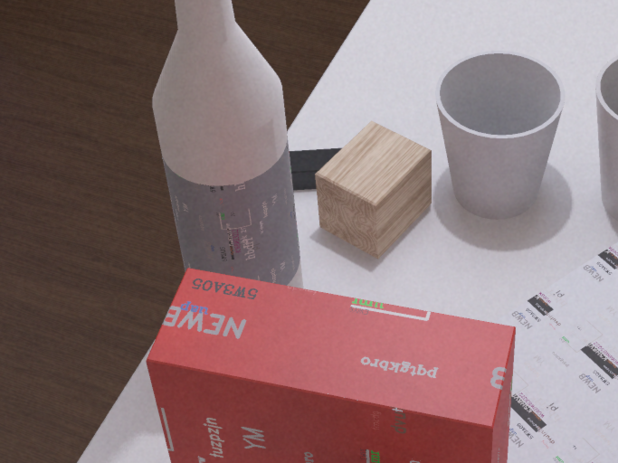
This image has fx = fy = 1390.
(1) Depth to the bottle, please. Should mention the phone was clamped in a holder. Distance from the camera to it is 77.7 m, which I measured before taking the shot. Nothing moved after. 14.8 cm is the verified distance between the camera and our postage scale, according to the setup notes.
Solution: About 77.7 cm, going by the photo. Is 77.7 m a typo?
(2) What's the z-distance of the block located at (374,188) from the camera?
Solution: 92.7 cm
